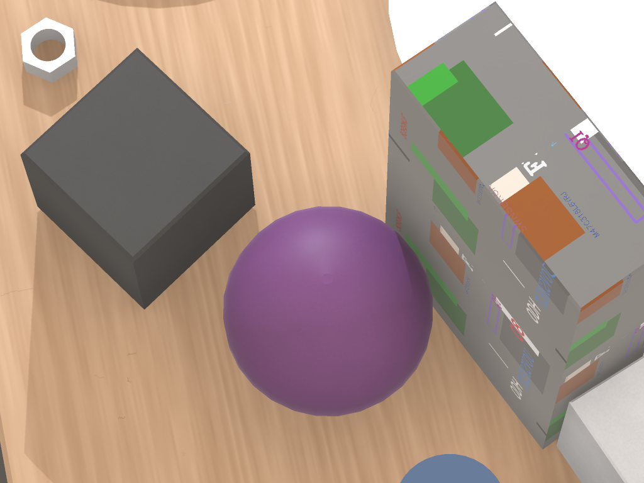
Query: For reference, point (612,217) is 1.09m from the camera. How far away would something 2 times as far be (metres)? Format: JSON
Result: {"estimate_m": 2.18}
